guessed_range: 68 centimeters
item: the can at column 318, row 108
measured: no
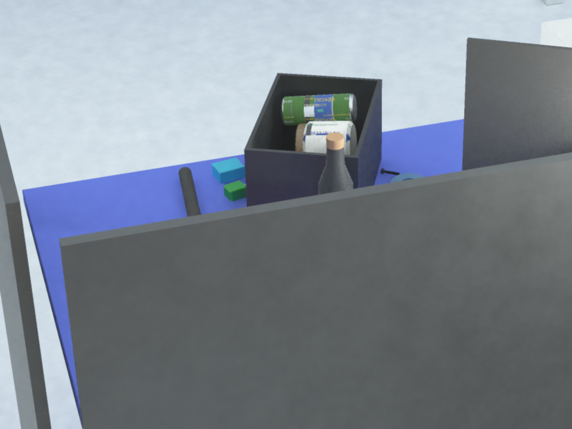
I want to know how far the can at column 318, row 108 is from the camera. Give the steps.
True size: about 13.9 cm
Edge pixels: (280, 111), (356, 107)
Size in the image = sqrt((356 - 280)^2 + (111 - 107)^2) = 76 px
Focal length: about 1550 px
Distance from the camera = focal length * true size / size in the image = 1550 * 13.9 / 76 = 283.5 cm
